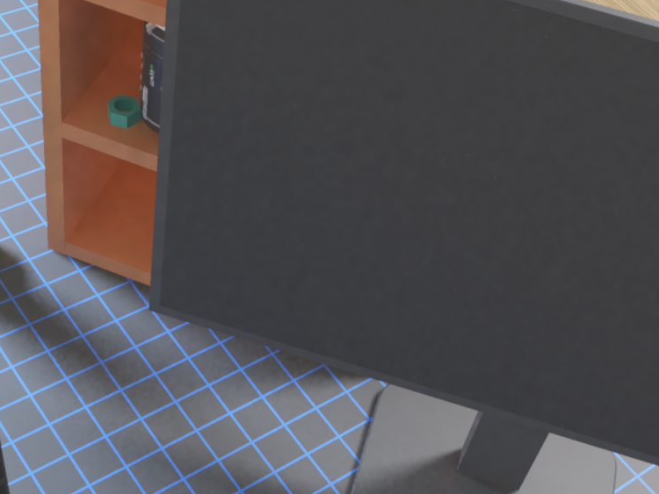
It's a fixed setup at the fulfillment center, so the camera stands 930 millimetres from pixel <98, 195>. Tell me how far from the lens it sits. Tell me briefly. Pixel <98, 195> is at a depth of 930 millimetres.
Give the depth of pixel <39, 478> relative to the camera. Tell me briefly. The range from the camera to pixel <39, 478> is 773 millimetres.
